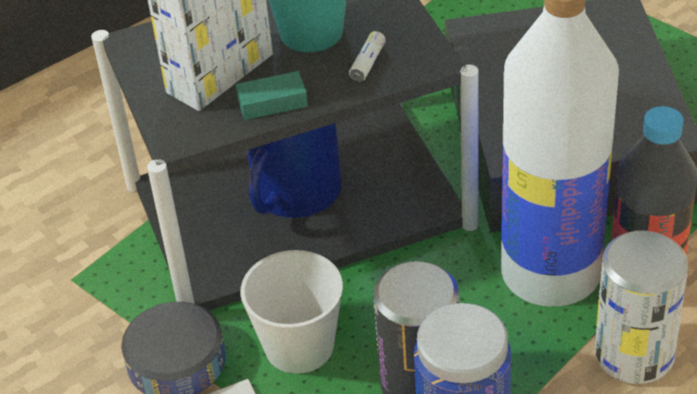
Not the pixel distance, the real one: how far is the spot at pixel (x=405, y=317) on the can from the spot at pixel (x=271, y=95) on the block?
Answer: 8.5 in
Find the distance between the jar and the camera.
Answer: 43.2 in
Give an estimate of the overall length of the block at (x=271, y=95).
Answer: 2.1 in
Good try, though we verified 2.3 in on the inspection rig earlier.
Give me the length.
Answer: 2.3 in
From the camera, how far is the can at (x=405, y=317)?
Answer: 49.2 in
